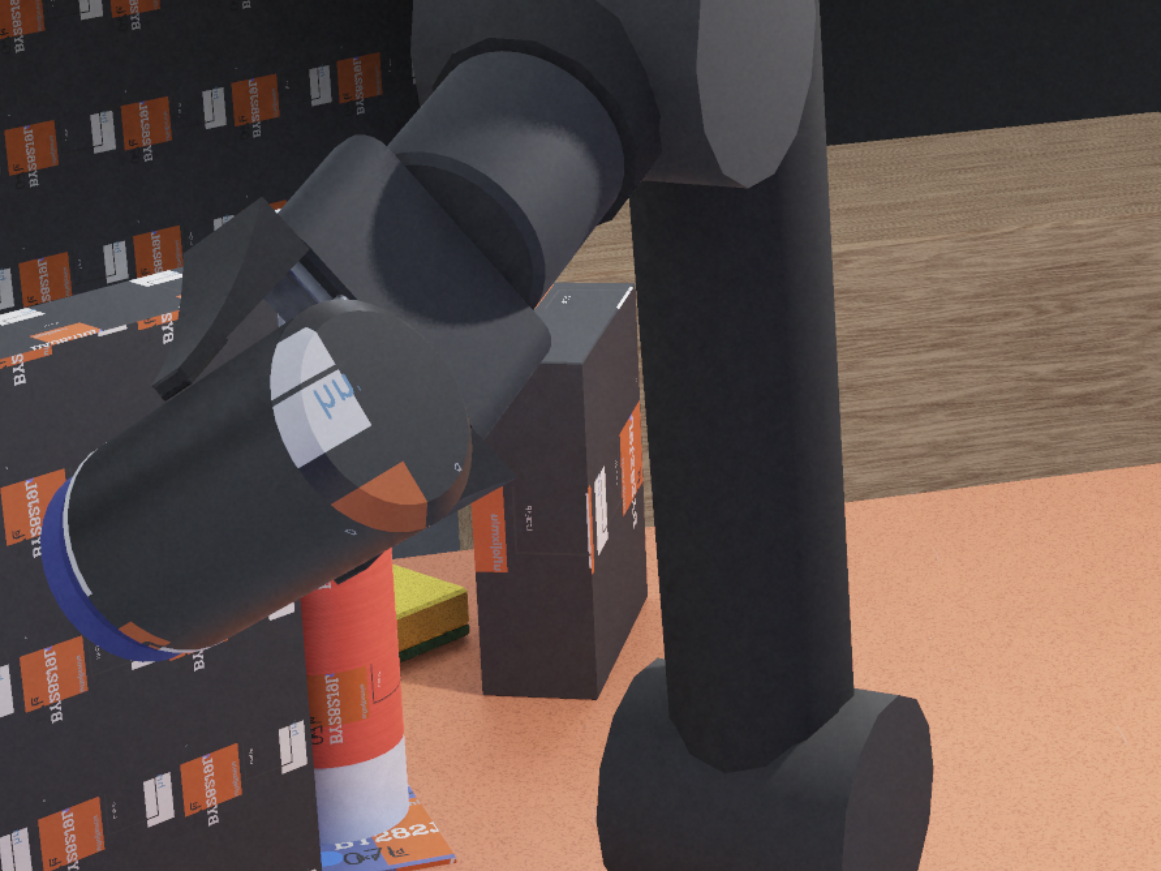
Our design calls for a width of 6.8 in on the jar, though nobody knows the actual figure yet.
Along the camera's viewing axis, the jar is 33.8 in out.
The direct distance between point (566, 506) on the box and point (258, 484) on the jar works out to 29.8 in.
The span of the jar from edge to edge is 2.7 in.
